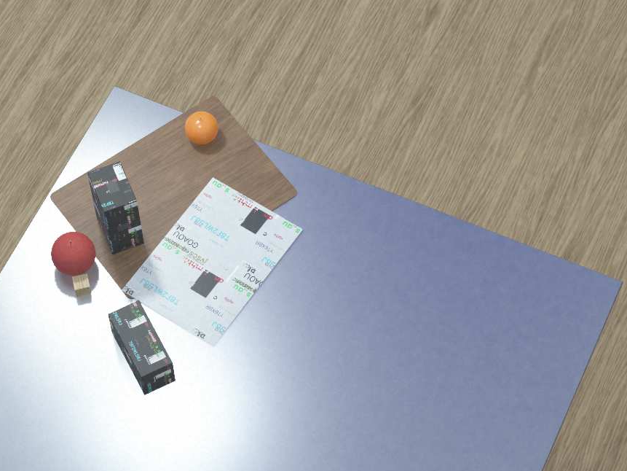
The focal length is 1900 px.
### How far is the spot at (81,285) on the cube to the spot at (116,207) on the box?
0.18 m.

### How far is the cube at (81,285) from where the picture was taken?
3.52 m.

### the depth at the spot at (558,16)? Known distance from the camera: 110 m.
110 m can't be right. It looks like about 4.87 m.

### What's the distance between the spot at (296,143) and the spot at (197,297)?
1.21 m.

